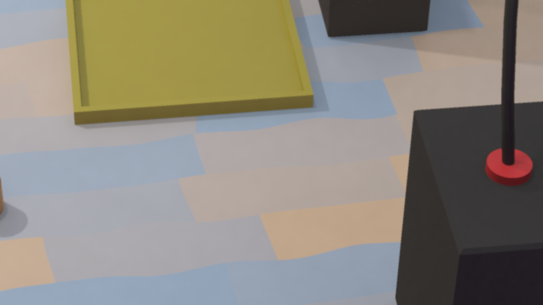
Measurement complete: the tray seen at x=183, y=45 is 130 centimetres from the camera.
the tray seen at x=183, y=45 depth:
130 centimetres
